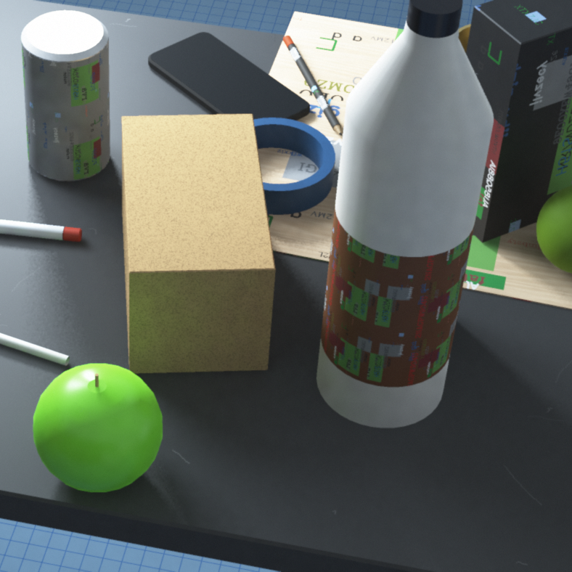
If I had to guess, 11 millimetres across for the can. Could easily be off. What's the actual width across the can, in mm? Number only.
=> 64
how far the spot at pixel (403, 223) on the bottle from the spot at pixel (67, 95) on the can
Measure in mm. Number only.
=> 348
